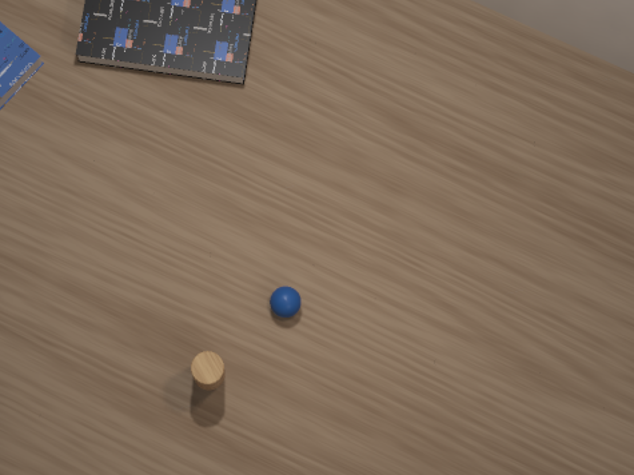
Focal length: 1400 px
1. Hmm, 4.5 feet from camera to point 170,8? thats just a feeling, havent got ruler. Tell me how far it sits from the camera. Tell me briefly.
Along the camera's viewing axis, point 170,8 is 6 feet out.
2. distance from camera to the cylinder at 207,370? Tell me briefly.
The depth at the cylinder at 207,370 is 5.5 feet.
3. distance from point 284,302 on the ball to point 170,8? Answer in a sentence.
Measured point to point, point 284,302 on the ball and point 170,8 are 1.4 feet apart.
